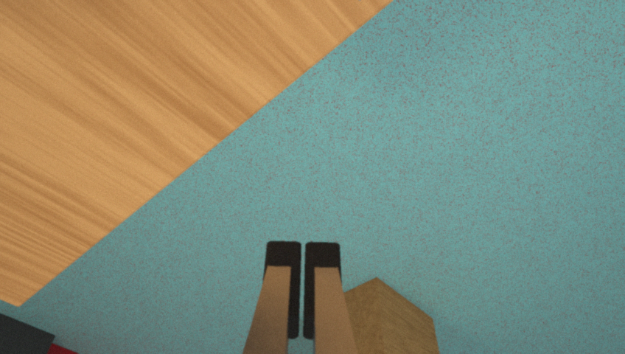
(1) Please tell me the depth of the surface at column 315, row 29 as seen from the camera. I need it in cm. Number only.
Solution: 22.2
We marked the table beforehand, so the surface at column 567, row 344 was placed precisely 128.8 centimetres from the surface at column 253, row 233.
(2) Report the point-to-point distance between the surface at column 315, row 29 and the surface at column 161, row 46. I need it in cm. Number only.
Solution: 8
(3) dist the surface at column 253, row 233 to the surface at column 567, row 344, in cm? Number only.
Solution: 128.8
